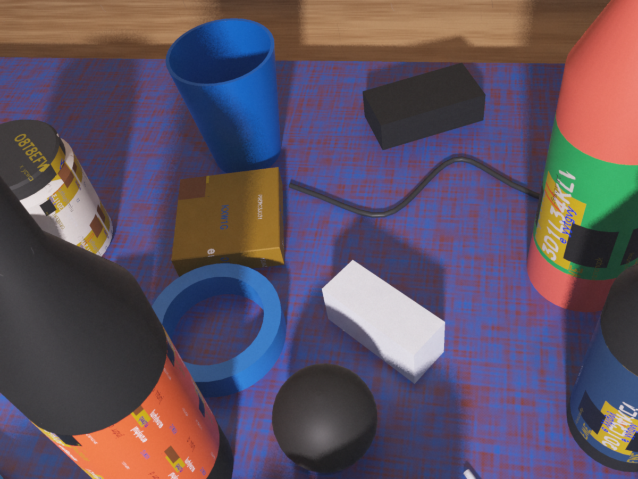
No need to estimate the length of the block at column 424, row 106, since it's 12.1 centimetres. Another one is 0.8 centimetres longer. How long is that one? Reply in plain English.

It works out to 12.9 centimetres.

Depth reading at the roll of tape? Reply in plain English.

Depth: 60.9 centimetres.

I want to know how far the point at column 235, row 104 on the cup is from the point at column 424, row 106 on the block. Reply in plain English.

19.9 centimetres

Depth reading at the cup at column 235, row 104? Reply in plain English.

The depth is 62.6 centimetres.

